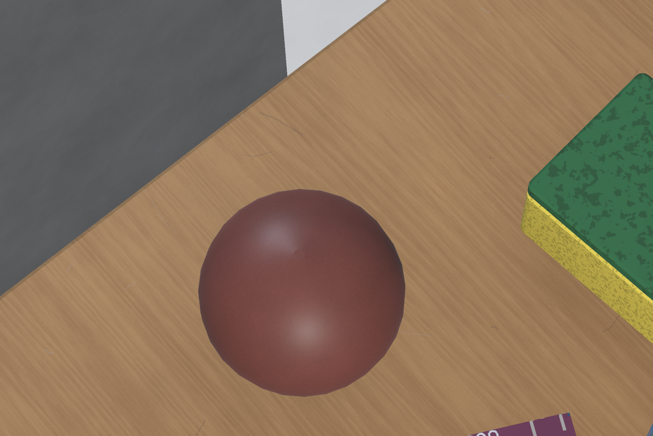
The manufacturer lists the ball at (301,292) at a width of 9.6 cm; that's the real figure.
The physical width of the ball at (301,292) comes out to 9.6 cm.
